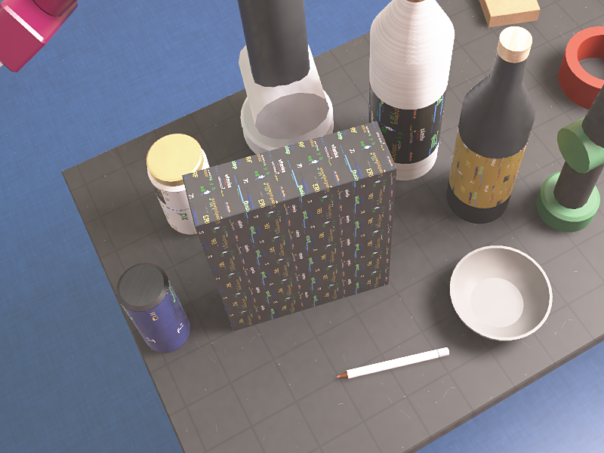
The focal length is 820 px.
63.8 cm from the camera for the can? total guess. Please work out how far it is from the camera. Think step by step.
Actual size: about 5.0 cm
Edge pixels: (131, 319), (177, 296)
Size in the image = sqrt((177 - 131)^2 + (319 - 296)^2) = 51 px
Distance from the camera = focal length * actual size / size in the image = 820 * 5.0 / 51 = 80.4 cm
